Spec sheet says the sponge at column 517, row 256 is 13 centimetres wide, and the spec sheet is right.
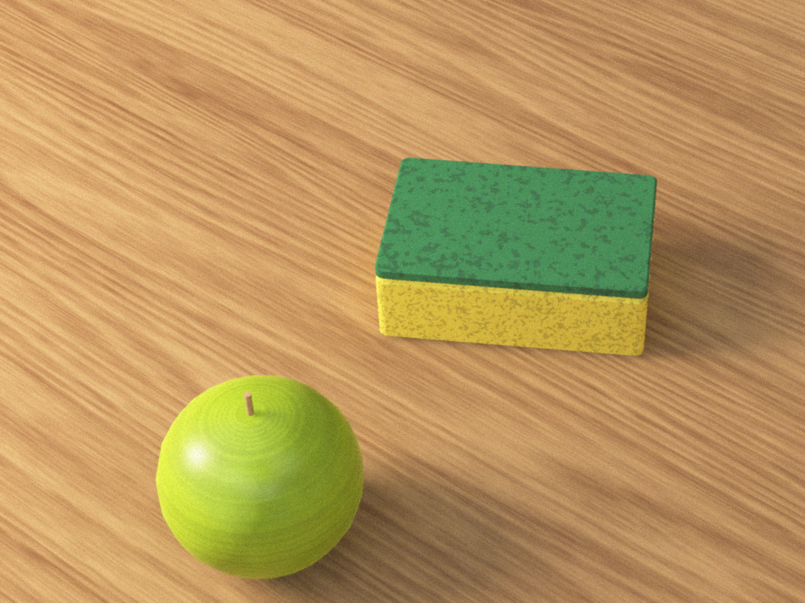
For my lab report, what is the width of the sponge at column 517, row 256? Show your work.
Physical size = 13.0 cm (as stated)
Answer: 13.0 cm
